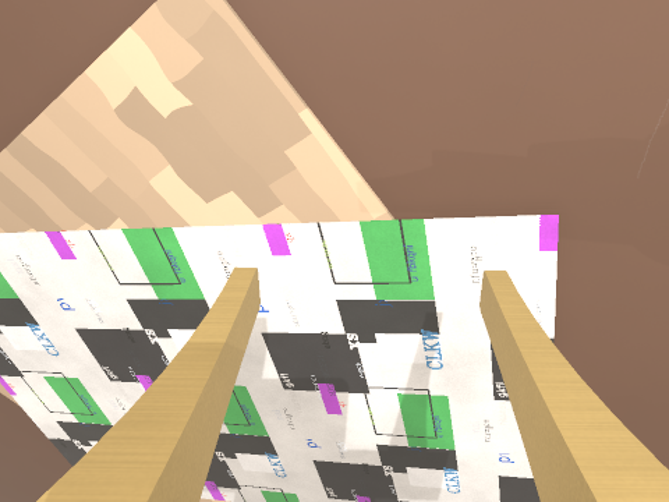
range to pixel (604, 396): 22 centimeters
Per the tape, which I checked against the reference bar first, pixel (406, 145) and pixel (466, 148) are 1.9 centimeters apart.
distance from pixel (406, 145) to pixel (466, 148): 1.9 centimeters
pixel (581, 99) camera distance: 15.3 centimeters
